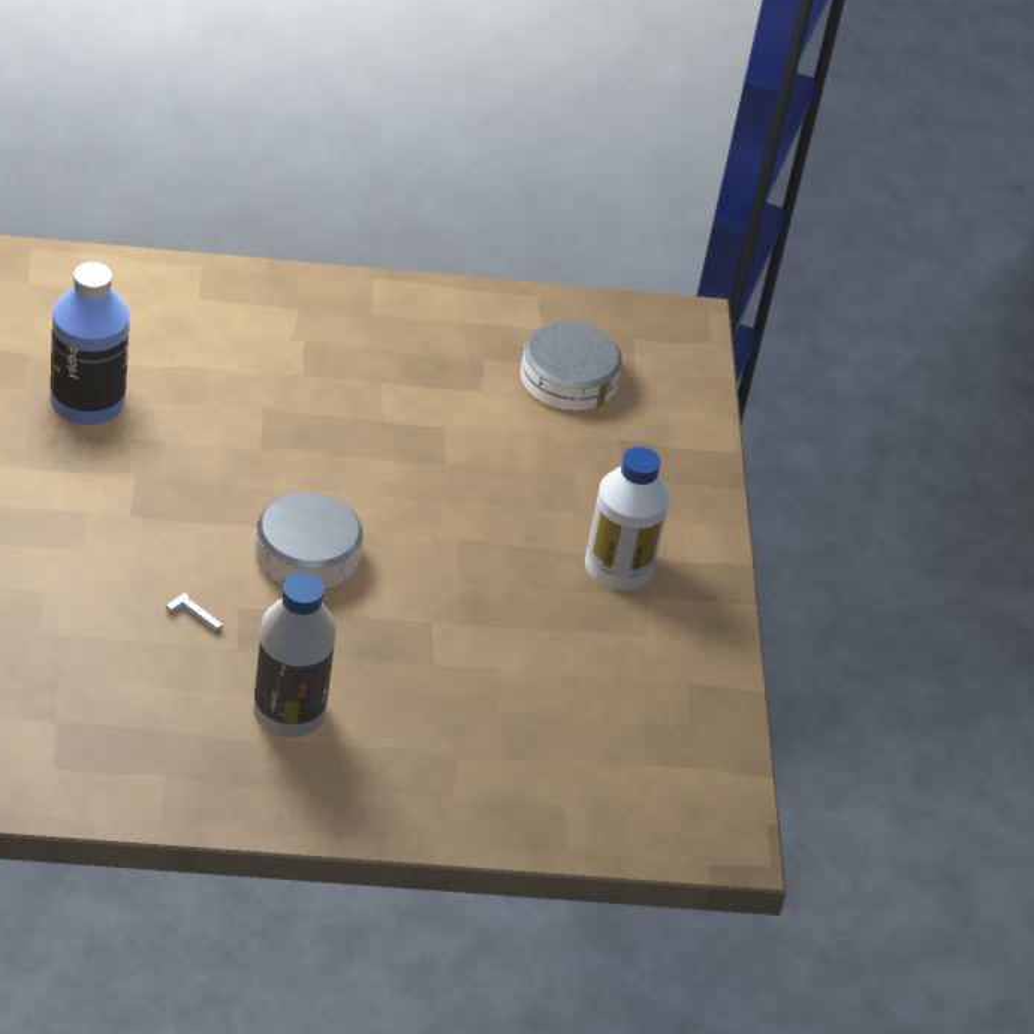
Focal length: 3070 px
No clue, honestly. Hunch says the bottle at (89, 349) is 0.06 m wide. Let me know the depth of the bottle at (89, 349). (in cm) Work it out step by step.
Physical size ≈ 6.2 cm
Edges: (51, 341), (127, 345)
Size in pixels = √((127 - 51)² + (345 - 341)²) = 76 px
Depth = focal length · physical size / size in pixels = 3070 · 6.2 / 76 = 250.4 cm
